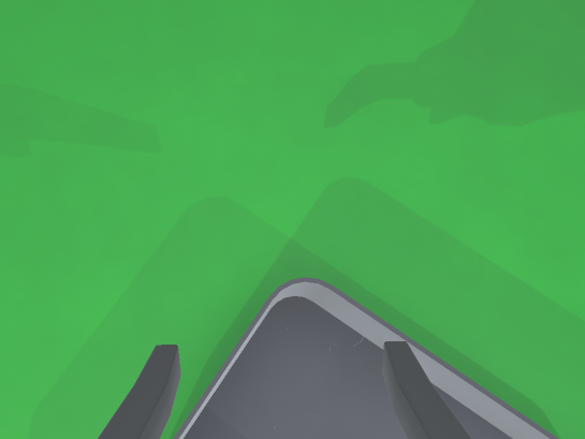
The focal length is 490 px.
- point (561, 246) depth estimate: 33.3 cm
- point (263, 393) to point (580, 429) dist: 19.3 cm
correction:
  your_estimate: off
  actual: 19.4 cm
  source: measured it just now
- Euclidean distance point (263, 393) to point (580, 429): 19.4 cm
